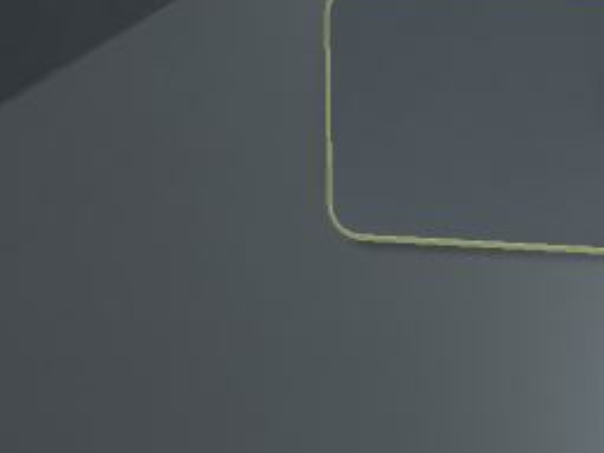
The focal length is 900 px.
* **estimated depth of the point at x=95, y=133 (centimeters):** 29.8
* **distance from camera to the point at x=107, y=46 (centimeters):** 29.2
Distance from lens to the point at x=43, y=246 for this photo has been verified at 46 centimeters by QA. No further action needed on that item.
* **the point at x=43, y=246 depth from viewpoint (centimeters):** 46
